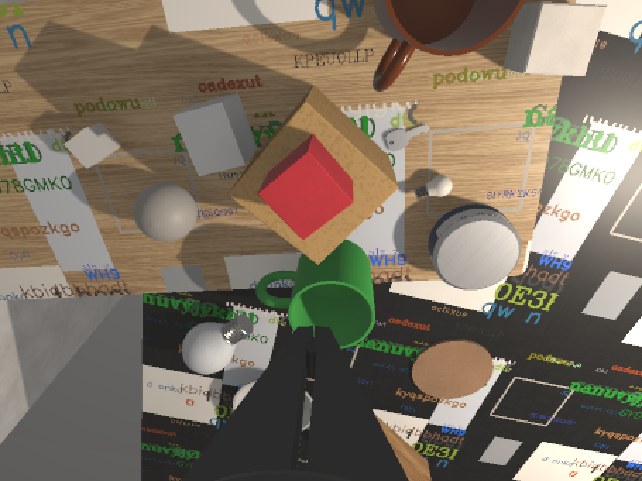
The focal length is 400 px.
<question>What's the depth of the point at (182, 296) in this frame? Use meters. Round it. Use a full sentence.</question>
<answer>The depth of the point at (182, 296) is 0.47 m.</answer>
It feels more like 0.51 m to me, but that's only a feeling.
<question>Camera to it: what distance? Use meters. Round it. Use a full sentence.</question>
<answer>The distance between the lens and the point at (182, 296) is 0.47 m.</answer>
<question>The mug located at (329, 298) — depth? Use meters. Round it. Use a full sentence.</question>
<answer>The mug located at (329, 298) has a depth from the camera of 0.45 m.</answer>
